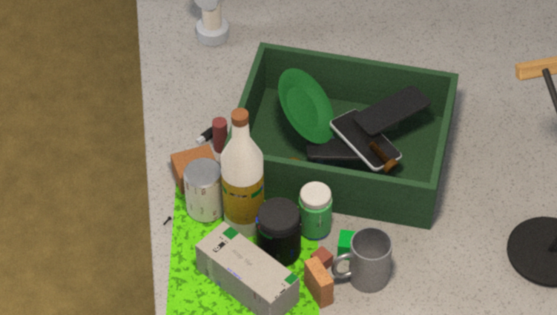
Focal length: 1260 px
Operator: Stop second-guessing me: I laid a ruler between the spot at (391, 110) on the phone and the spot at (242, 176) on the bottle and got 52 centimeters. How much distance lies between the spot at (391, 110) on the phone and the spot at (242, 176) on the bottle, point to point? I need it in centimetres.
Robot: 52
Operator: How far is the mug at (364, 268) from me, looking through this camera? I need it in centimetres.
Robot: 310
